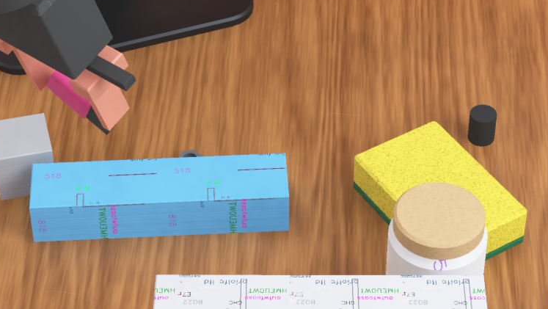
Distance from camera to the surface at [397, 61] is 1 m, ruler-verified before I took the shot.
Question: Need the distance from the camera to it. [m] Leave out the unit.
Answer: 1

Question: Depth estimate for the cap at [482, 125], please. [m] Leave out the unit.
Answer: 0.94

